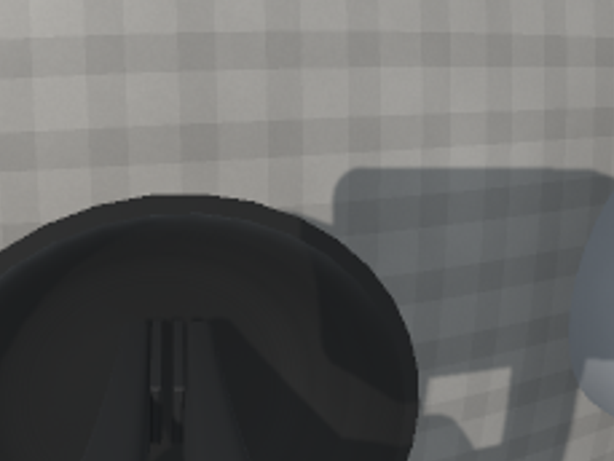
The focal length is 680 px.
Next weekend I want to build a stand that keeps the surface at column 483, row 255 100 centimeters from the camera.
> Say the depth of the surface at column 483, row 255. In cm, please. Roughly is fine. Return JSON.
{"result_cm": 15}
